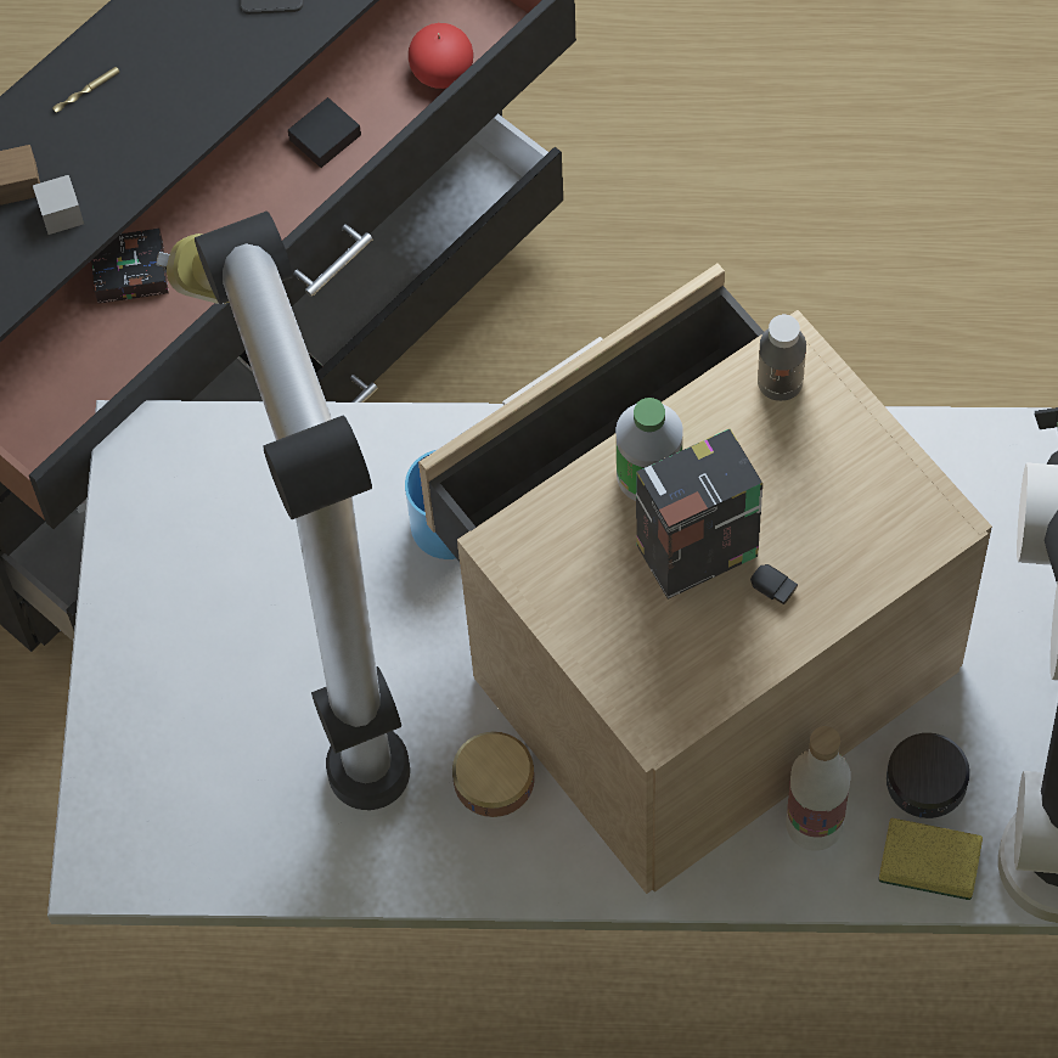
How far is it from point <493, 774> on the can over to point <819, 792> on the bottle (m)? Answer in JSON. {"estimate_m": 0.36}
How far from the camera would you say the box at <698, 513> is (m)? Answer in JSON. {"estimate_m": 3.06}
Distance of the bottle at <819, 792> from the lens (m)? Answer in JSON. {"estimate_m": 3.31}
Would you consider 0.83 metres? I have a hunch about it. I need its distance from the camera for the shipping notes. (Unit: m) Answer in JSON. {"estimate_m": 3.31}
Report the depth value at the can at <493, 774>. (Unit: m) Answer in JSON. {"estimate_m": 3.45}
